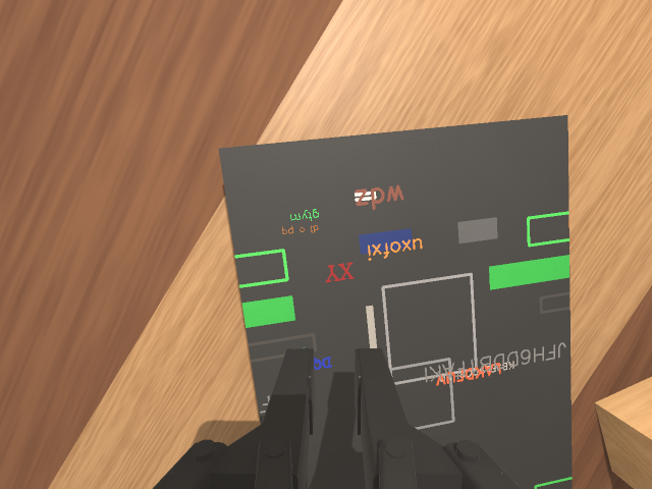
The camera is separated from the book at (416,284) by 159 mm.
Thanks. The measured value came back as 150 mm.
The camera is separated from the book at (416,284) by 150 mm.
